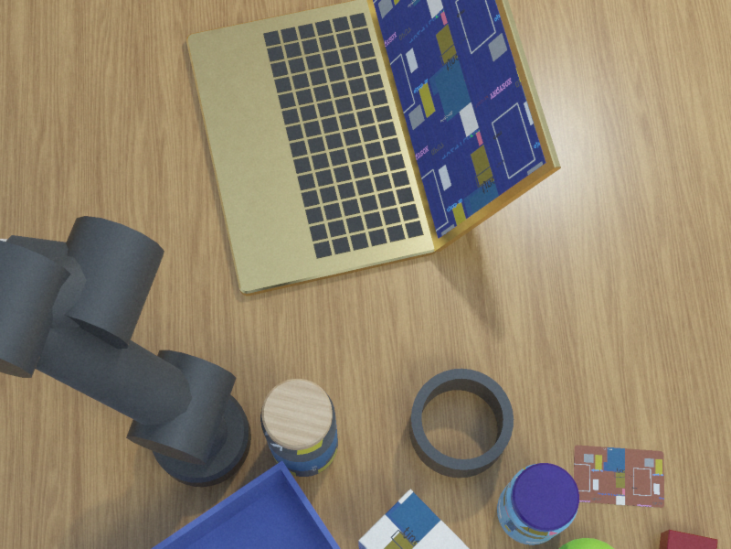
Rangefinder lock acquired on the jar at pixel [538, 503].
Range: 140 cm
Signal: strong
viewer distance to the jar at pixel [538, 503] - 140 cm
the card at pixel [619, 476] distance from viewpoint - 156 cm
